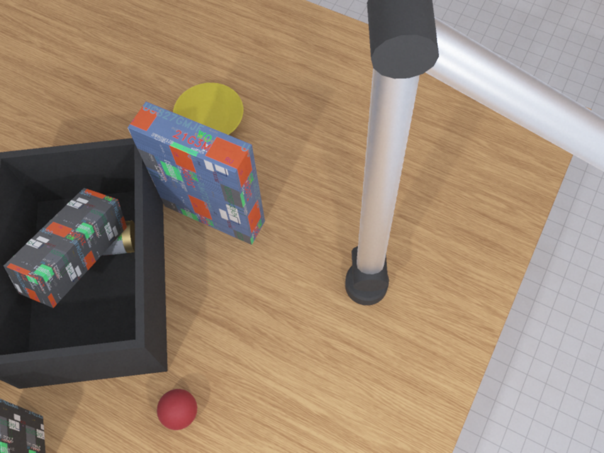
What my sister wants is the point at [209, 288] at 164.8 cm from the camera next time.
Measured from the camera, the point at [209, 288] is 121.6 cm away.
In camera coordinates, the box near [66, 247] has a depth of 107.4 cm.
